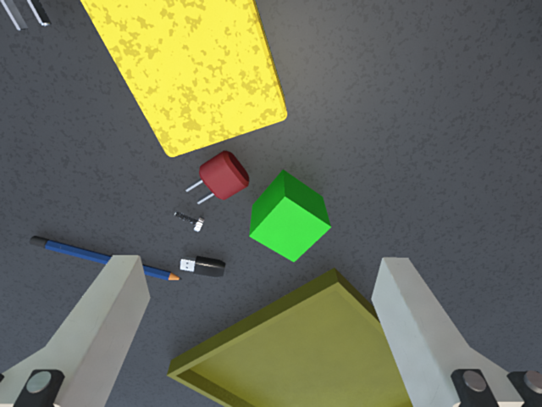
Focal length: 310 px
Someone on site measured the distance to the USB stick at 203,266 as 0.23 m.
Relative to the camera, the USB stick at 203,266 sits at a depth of 0.23 m.
